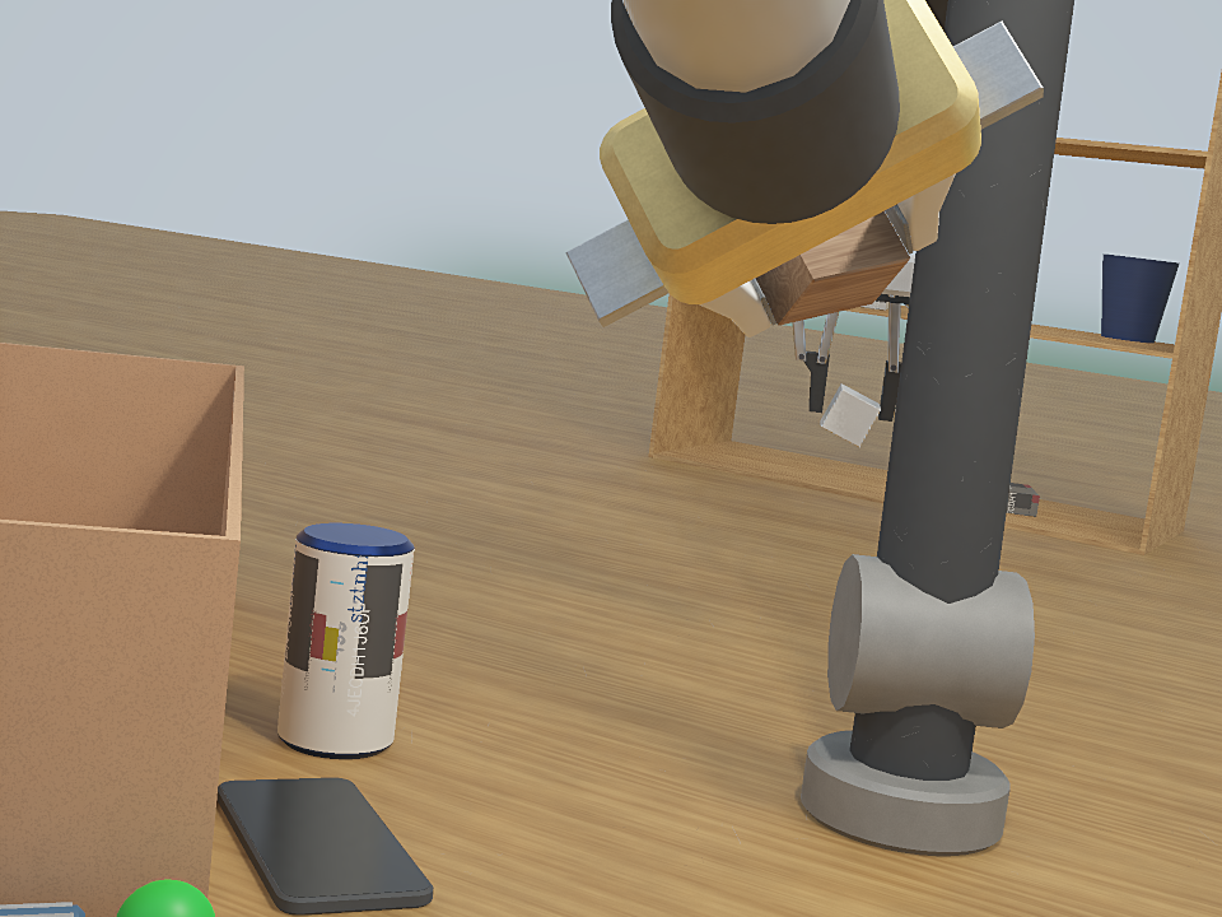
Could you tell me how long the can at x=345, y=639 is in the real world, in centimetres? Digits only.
13.1
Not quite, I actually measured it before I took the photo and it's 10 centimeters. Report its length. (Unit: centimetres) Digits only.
10
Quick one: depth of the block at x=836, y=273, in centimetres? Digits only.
38.1
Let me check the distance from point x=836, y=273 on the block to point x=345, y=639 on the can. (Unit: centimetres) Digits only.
39.6
